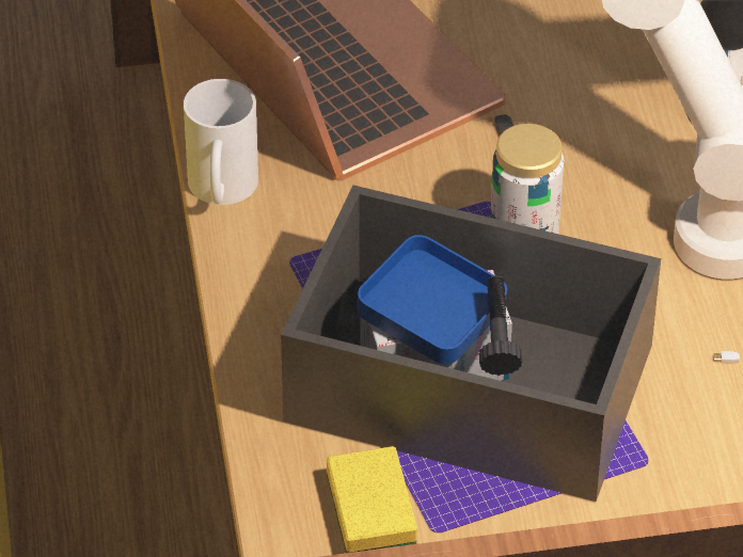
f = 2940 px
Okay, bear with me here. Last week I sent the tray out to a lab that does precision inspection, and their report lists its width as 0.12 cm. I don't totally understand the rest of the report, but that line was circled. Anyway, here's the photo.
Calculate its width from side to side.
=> That 0.12 cm doesn't fit this picture. I'd estimate 0.12 m.
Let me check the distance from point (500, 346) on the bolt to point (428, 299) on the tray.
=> 0.11 m
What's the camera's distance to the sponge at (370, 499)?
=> 2.62 m
